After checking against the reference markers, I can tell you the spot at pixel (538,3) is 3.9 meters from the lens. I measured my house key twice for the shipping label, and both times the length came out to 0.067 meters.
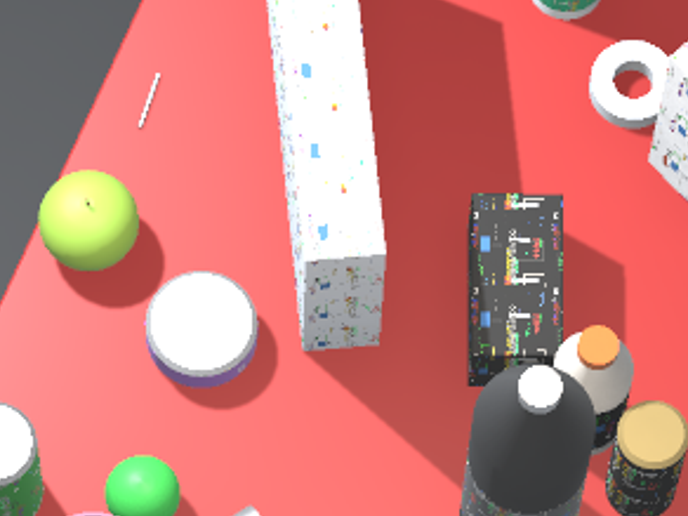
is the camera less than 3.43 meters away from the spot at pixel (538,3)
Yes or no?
No.

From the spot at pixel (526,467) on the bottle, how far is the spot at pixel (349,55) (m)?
0.36 meters.

